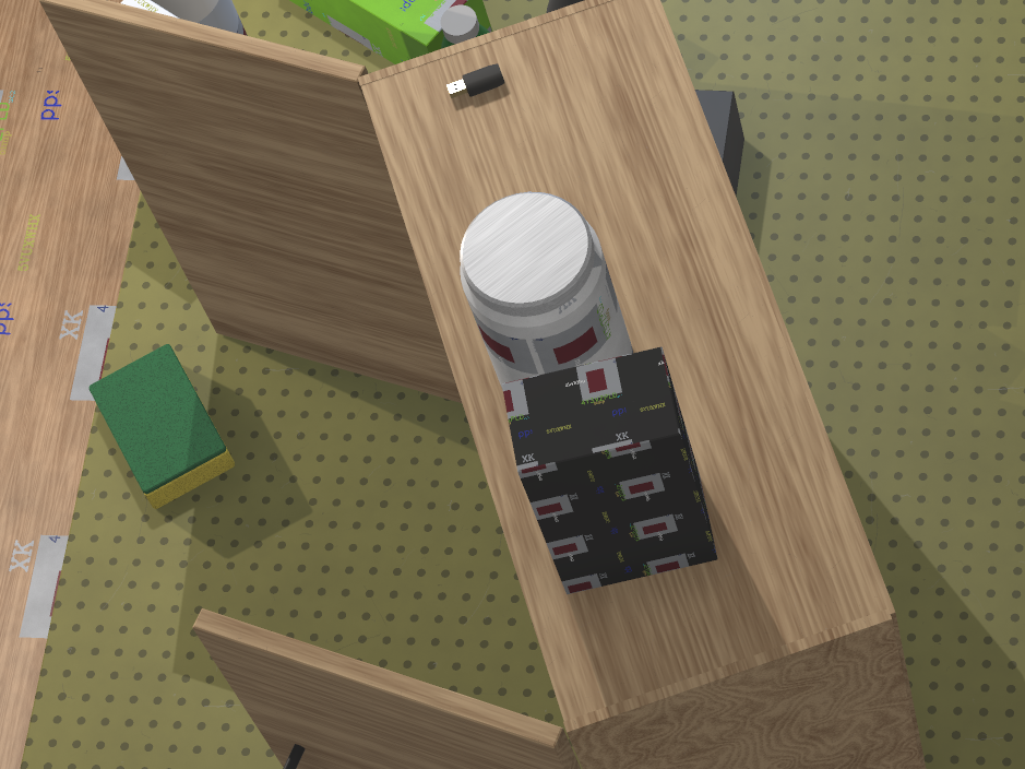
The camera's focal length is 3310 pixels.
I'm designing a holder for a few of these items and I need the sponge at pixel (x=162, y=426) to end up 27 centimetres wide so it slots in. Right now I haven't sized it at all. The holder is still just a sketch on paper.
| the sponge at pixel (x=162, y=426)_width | 7 centimetres. |
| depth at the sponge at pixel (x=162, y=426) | 266 centimetres. |
